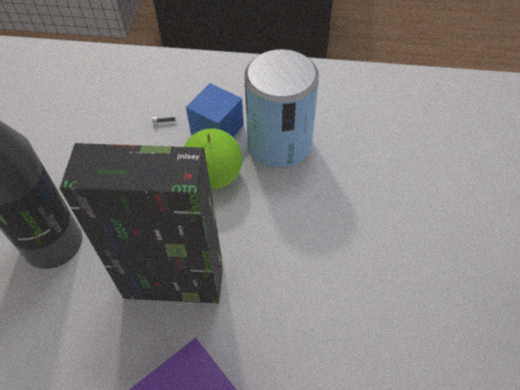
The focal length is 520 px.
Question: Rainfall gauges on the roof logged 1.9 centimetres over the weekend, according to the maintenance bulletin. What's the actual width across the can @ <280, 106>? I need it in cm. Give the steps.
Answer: Distance from the camera: about 52.2 cm
Opposite edges: (246, 108), (315, 108)
Apparent size = 315 - 246 = 69 px
True size = distance from the camera * apparent size / focal length = 52.2 * 69 / 520 = 6.9 cm
